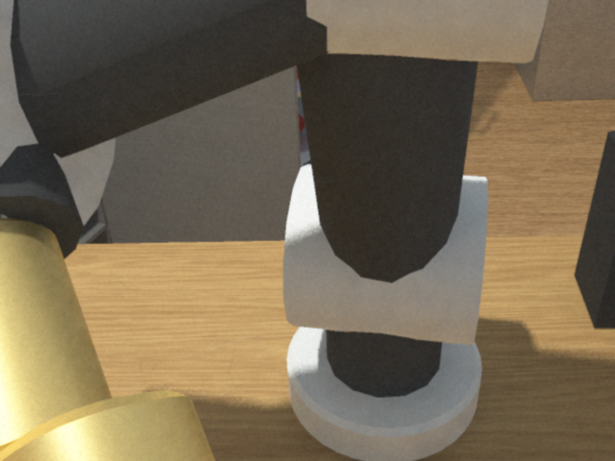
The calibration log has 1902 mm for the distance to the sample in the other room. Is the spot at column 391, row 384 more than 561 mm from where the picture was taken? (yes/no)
No
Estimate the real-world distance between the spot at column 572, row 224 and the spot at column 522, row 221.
121 mm
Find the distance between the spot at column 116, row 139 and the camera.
1297 mm
